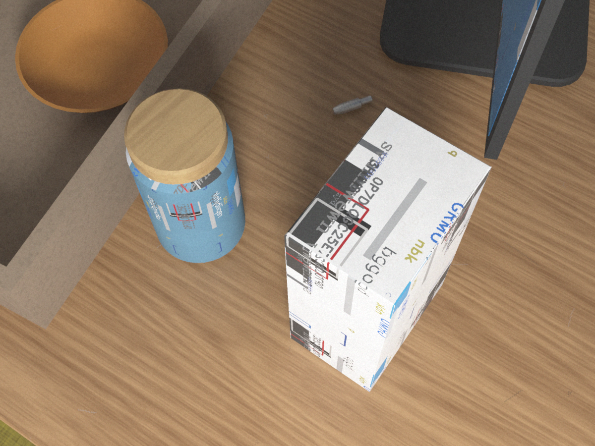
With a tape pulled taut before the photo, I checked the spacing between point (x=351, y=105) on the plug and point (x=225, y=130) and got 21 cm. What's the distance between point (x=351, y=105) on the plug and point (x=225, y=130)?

21 cm

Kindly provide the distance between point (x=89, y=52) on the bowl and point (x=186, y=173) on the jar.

approx. 28.8 cm

